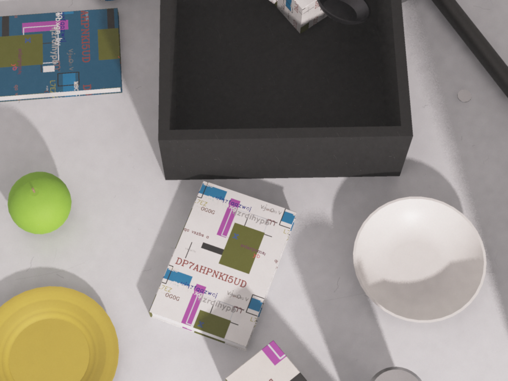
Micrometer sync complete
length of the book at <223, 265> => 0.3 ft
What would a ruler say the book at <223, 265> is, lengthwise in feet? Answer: Along its longest axis, the book at <223, 265> measures 0.3 ft.
